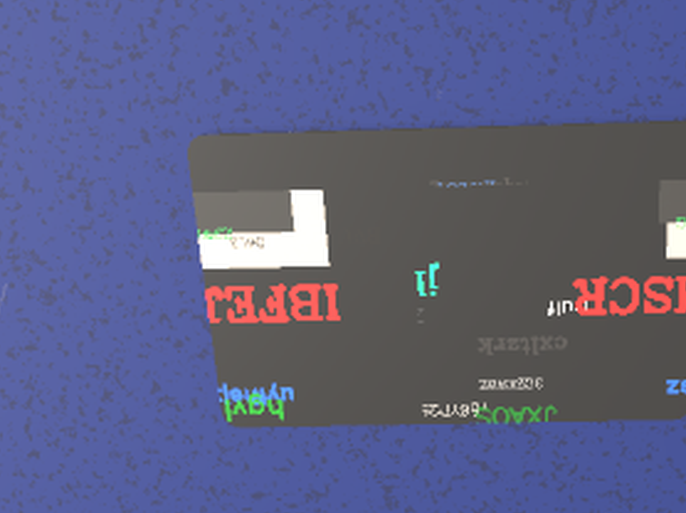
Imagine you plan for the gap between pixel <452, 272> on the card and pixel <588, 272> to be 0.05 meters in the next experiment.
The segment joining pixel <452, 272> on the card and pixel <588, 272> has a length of 0.02 meters.
